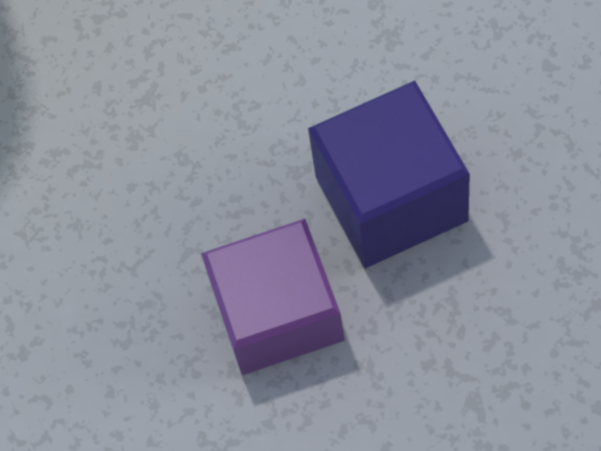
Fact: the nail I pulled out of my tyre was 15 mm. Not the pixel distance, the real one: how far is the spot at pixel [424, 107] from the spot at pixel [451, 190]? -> 17 mm.
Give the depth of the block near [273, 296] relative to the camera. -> 314 mm.
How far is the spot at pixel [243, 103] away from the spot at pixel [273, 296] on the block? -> 55 mm.
